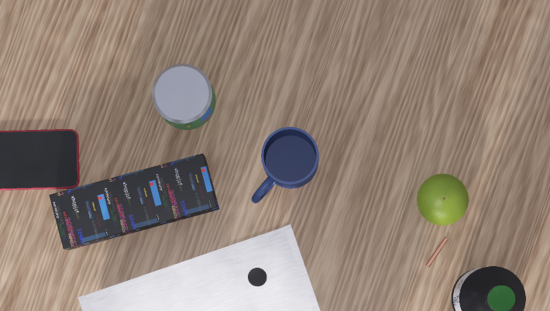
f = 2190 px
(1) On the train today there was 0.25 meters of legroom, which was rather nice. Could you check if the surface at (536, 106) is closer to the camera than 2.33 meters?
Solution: no
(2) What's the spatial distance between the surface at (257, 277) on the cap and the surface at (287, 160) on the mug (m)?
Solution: around 0.31 meters
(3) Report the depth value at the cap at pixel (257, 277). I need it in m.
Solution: around 2.49 meters
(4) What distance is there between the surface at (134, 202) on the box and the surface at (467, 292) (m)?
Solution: around 0.44 meters
